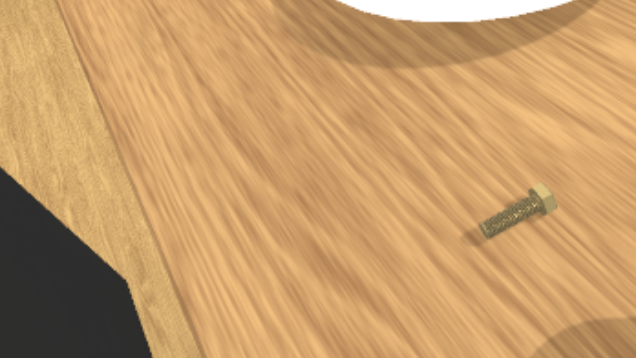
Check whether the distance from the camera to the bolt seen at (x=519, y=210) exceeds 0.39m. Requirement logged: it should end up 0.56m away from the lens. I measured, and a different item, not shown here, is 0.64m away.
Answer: No.
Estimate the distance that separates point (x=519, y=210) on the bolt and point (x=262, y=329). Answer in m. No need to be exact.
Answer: 0.09m.
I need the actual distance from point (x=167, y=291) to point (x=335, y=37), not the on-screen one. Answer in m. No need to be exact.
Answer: 0.91m.
